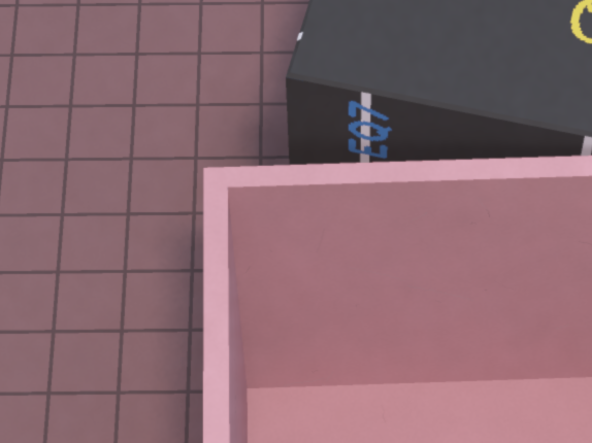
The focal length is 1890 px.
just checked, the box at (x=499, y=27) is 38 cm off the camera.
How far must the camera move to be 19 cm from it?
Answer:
19 cm
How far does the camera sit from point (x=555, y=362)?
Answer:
around 41.9 cm
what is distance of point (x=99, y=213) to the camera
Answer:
around 45.4 cm
